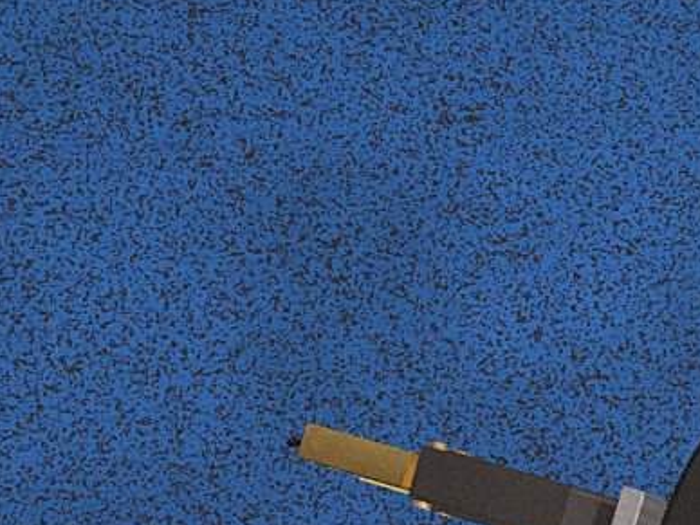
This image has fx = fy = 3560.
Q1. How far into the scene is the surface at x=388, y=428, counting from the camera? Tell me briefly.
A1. Its depth is about 202 cm.

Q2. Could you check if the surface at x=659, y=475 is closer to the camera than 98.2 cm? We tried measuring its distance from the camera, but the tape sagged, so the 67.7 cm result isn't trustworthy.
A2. no

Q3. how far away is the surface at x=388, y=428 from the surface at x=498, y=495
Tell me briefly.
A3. I'd say 115 cm.

